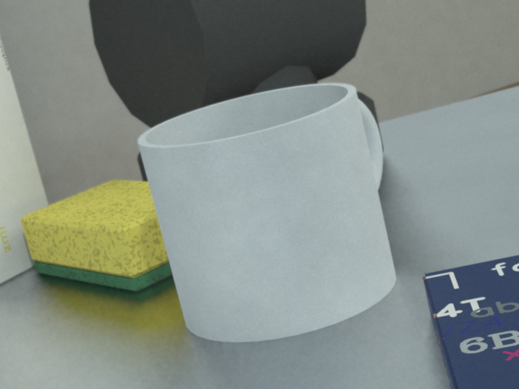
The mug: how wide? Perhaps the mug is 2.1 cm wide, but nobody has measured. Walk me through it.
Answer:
Depth ≈ 43.4 cm
Opposite edges: (164, 243), (379, 187)
Size in pixels = √((379 - 164)² + (243 - 187)²) = 222 px
Focal length ≈ 1140 px
True size = depth · size in pixels / focal length = 43.4 · 222 / 1140 = 8.5 cm
